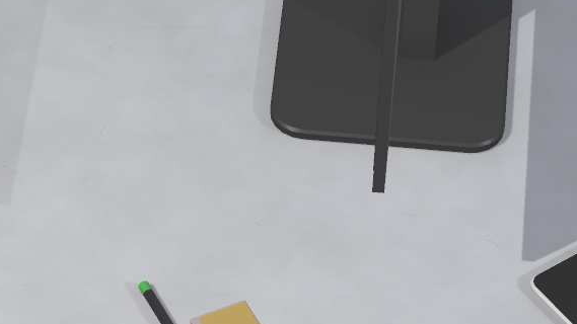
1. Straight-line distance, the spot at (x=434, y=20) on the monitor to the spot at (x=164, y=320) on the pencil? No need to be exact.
The distance is about 1 foot.
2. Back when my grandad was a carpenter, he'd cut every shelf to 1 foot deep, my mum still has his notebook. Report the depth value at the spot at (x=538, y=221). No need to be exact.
Roughly 9 feet.
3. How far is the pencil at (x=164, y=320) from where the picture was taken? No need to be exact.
Around 8 feet.
